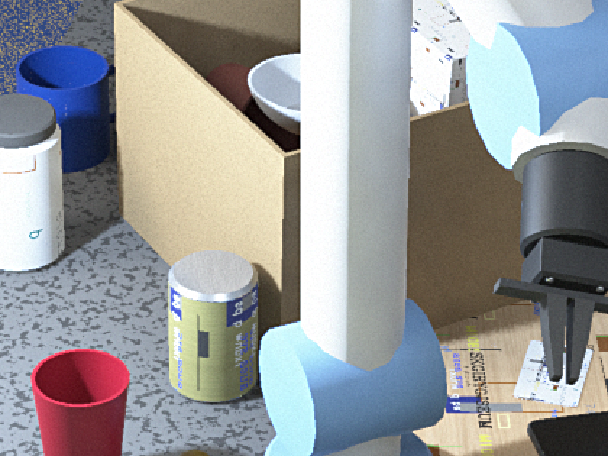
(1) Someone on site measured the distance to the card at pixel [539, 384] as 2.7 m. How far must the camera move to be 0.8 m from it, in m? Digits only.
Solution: 1.9
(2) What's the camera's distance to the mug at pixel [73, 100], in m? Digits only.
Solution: 2.98
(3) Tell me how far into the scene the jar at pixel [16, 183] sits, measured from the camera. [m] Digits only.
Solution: 2.79
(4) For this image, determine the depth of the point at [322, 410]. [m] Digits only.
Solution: 2.39
